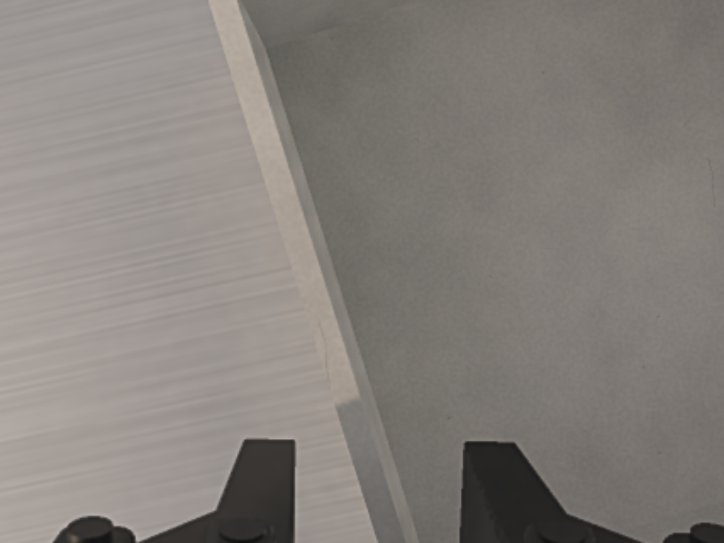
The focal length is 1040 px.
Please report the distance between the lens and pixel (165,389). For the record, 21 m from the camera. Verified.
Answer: I think there's been a mix-up: it looks like 20.6 cm, not 21 m.
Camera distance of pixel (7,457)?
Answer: 20.6 cm
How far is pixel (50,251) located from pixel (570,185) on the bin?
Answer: 10.2 cm
